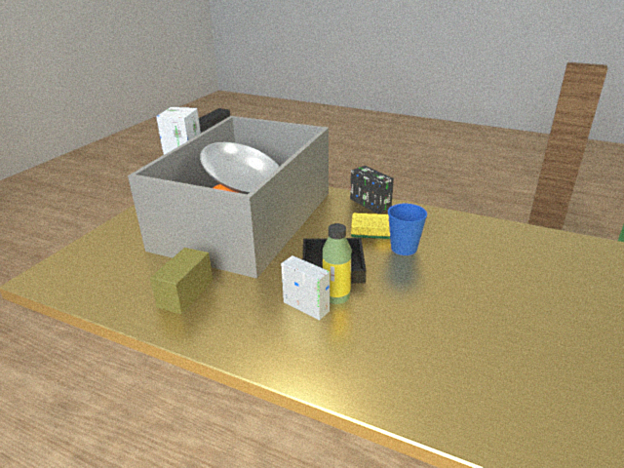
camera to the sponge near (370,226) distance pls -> 1027 millimetres, roughly.
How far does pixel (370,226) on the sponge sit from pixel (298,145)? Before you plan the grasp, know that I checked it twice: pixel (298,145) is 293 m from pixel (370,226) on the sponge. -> 293 m can't be right. It looks like about 293 millimetres.
